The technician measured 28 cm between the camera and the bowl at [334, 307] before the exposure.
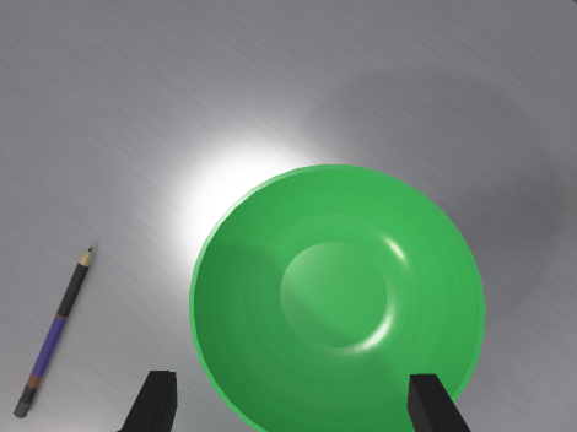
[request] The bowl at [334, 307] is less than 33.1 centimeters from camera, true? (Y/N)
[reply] Y
